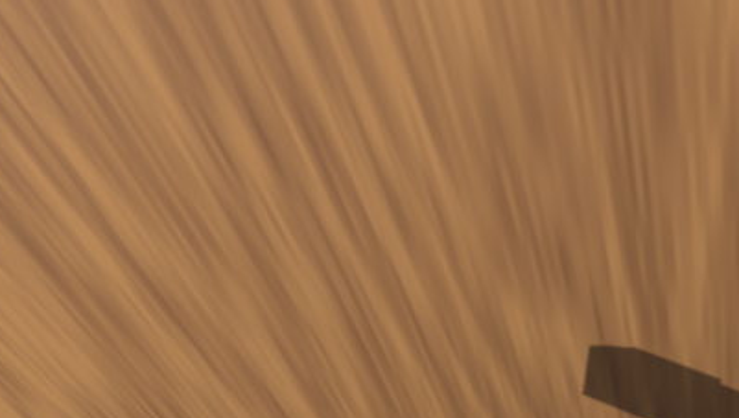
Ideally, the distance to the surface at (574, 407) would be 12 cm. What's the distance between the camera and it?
15 cm.

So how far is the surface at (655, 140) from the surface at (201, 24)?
6 cm.

